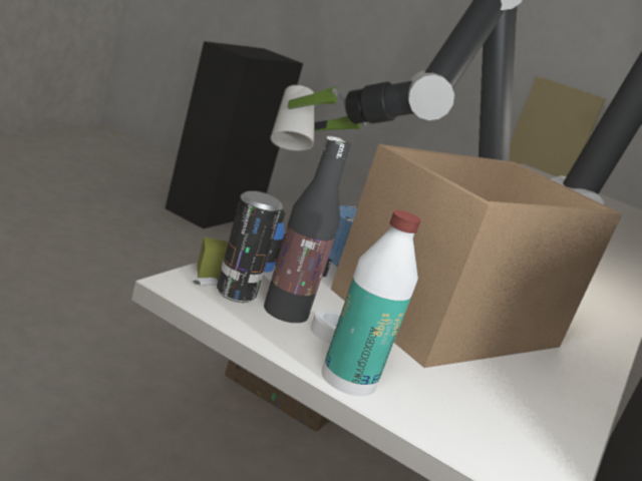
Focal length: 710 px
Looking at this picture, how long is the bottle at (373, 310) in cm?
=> 20.7 cm.
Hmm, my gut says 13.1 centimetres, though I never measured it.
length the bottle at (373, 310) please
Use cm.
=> 20.7 cm.
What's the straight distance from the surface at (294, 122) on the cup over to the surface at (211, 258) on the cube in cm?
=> 44.5 cm.
